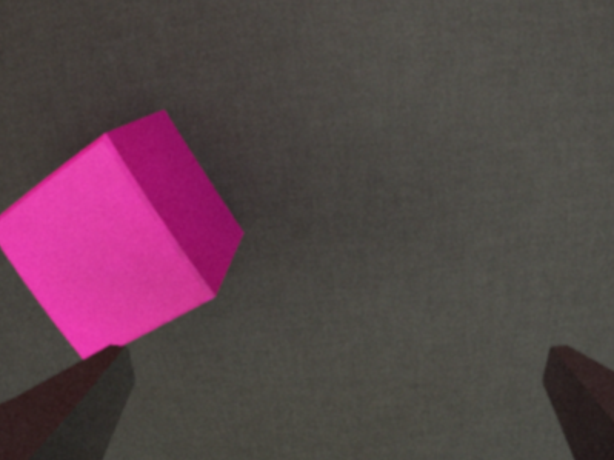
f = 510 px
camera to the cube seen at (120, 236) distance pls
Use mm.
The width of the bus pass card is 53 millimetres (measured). Estimated at 156 millimetres.
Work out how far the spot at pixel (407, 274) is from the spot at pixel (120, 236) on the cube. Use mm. Around 125 millimetres, point to point.
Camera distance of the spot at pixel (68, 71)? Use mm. It's 199 millimetres away.
